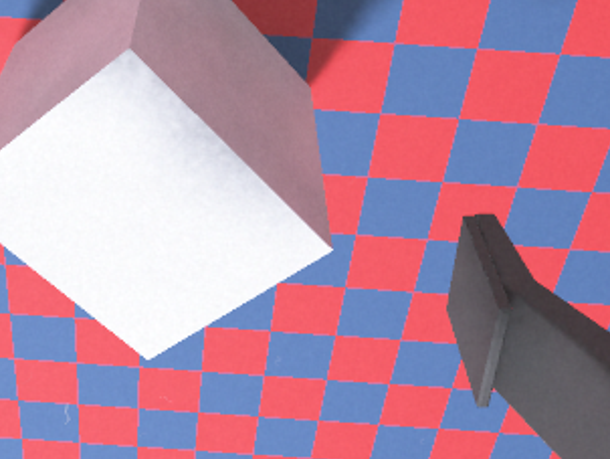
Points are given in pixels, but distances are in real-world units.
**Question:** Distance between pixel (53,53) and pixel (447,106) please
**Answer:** 10 cm

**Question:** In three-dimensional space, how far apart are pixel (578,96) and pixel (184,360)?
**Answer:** 13.9 cm

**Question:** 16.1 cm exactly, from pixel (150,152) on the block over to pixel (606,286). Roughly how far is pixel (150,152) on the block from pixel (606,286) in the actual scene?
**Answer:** 16.1 cm

